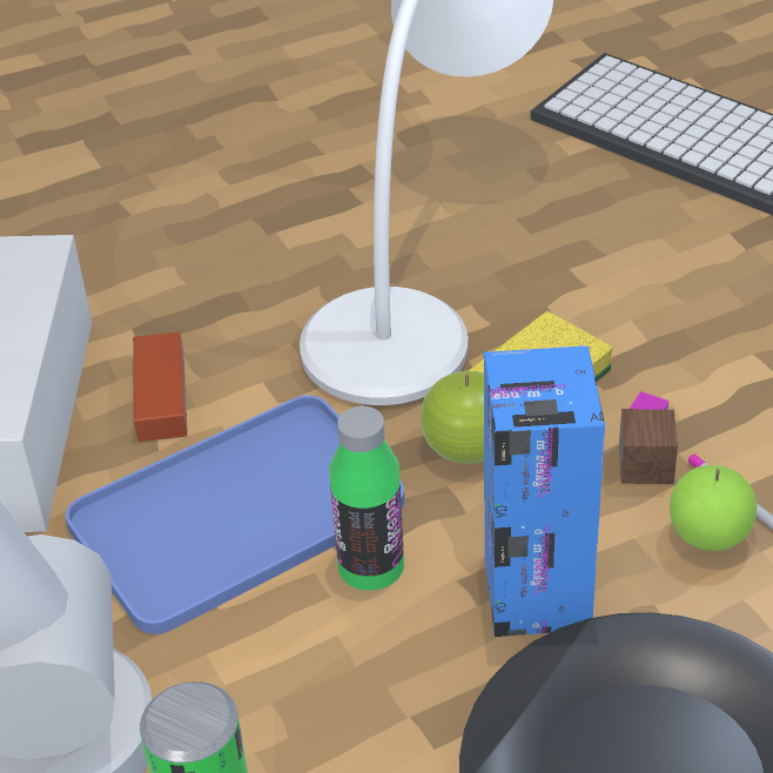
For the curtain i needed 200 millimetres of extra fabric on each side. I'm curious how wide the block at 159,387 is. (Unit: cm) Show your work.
Depth ≈ 125.0 cm
Endpoints: (134, 388), (184, 385)
Apparent span = √((184 − 134)² + (388 − 385)²) = 50 px
Focal length ≈ 1630 px
Physical span = depth × apparent span / focal length = 125.0 × 50 / 1630 = 3.8 cm
